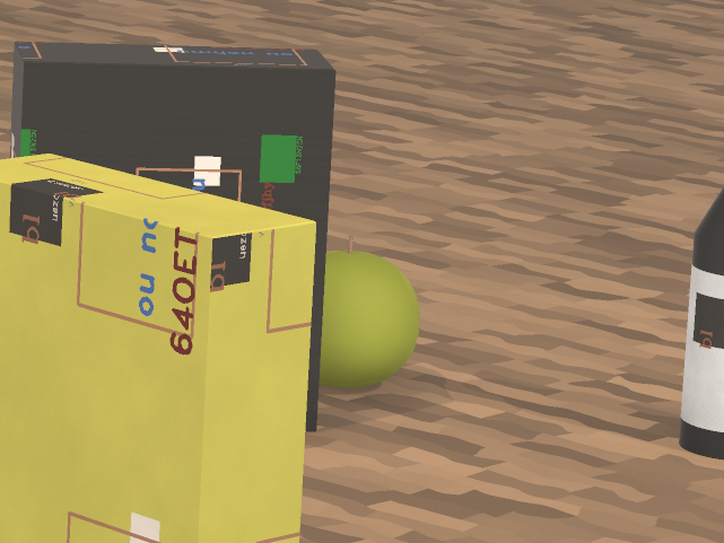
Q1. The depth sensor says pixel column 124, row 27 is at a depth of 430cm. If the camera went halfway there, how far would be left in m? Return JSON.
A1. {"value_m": 2.15}

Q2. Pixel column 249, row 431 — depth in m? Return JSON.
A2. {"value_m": 2.14}

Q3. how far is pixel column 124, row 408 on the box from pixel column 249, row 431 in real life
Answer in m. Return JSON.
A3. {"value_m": 0.07}

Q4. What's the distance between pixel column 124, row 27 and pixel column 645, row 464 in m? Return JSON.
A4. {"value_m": 1.69}

